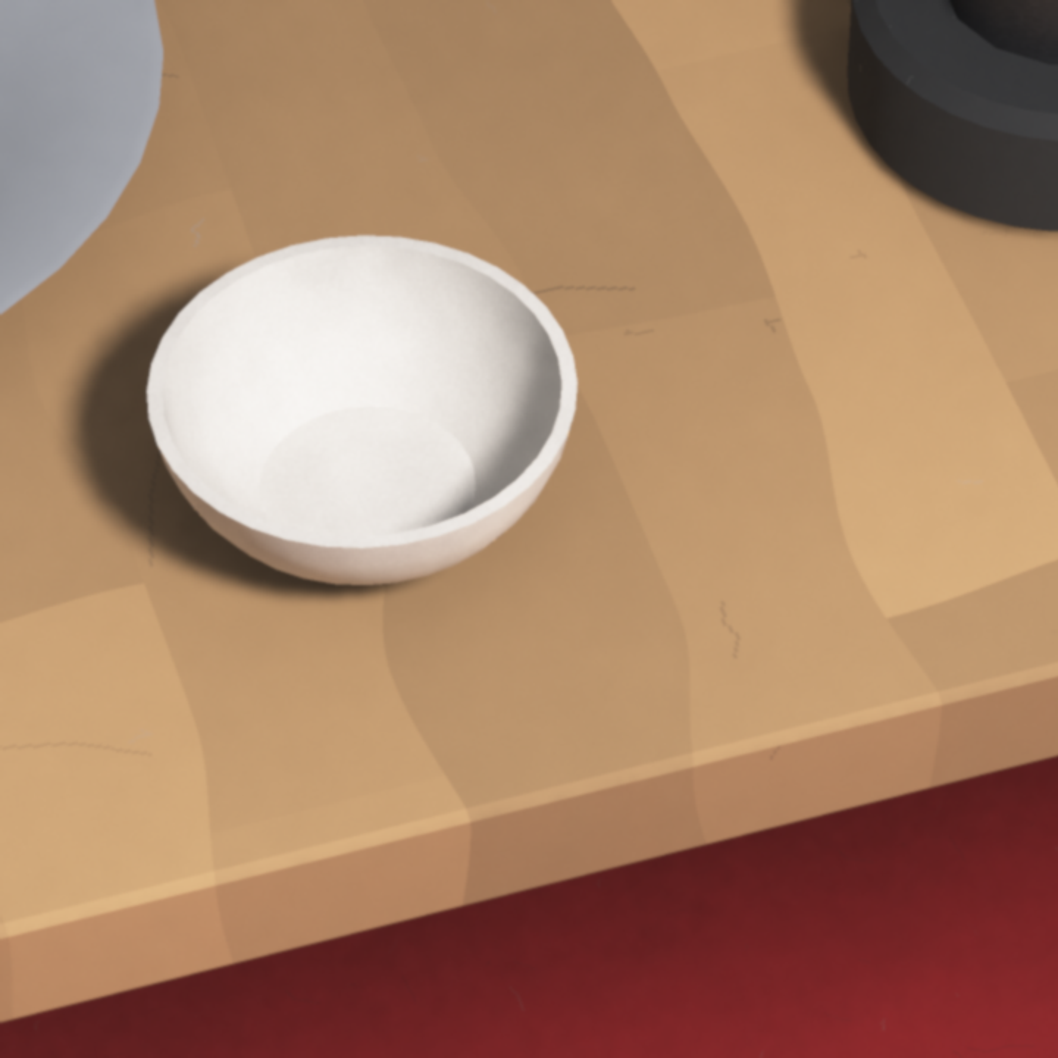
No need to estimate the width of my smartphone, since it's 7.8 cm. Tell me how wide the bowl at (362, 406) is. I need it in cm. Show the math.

Depth ≈ 95.5 cm
Edges: (149, 409), (573, 409)
Span in pixels = 573 - 149 = 424 px
Focal length ≈ 4760 px
Physical span = depth × span in pixels / focal length = 95.5 × 424 / 4760 = 8.5 cm
